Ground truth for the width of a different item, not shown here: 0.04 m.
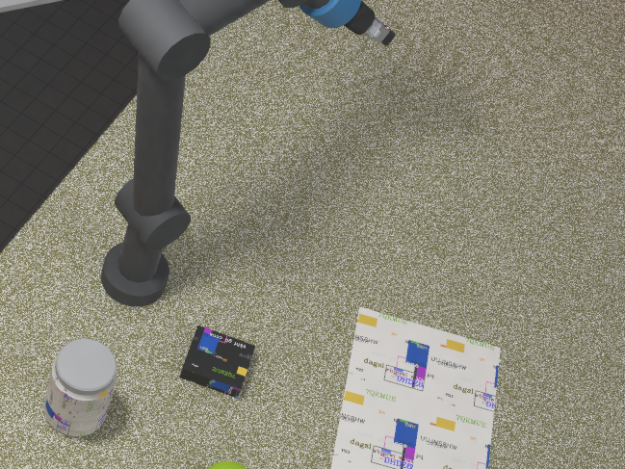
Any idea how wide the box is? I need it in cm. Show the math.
Distance: about 186.5 cm
Edges: (189, 351), (246, 372)
Apparent span = sqrt((246 - 189)^2 + (372 - 351)^2) = 61 px
Focal length: about 1420 px
Actual span = distance * apparent span / focal length = 186.5 * 61 / 1420 = 8.0 cm
